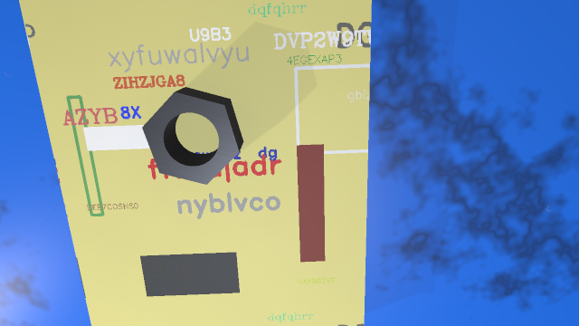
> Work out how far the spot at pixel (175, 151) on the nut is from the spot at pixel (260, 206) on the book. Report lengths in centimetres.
5.3 cm
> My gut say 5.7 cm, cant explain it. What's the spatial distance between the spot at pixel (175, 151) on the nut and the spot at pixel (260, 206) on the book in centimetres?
5.3 cm
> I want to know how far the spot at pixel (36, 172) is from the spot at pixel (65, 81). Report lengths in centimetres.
7.3 cm
